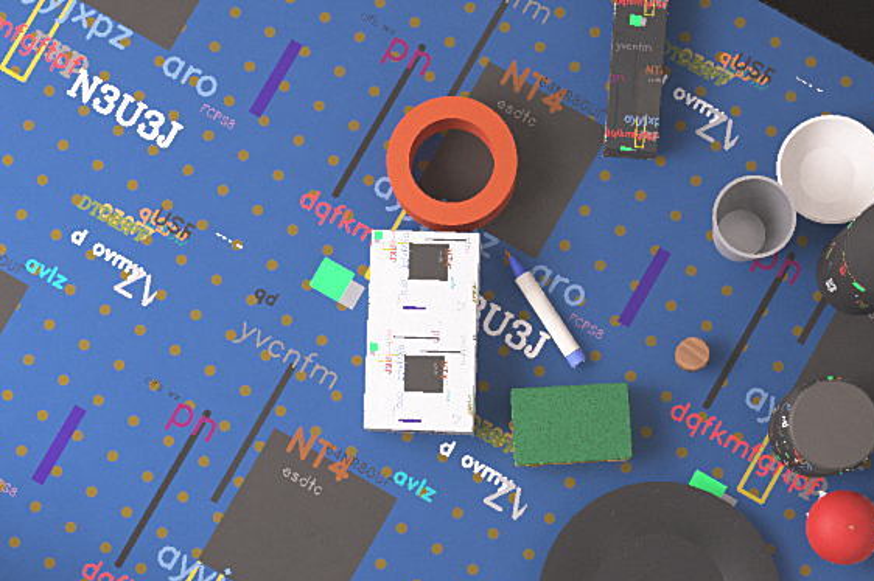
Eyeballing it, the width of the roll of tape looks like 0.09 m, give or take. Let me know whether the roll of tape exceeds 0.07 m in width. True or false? true
